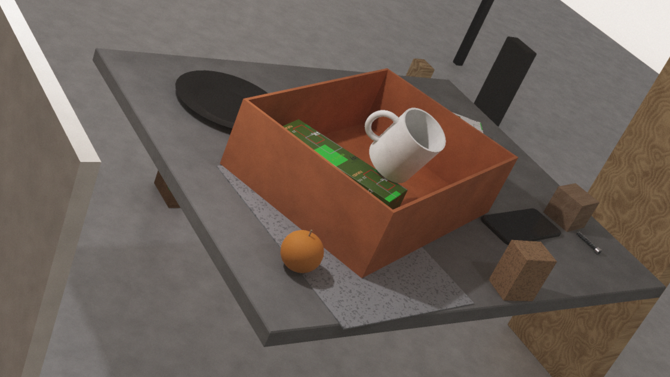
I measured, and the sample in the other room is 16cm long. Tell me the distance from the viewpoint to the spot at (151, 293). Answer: 250cm
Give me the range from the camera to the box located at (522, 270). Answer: 140cm
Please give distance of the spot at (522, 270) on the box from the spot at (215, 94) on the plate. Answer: 62cm
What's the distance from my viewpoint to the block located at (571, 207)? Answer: 169cm
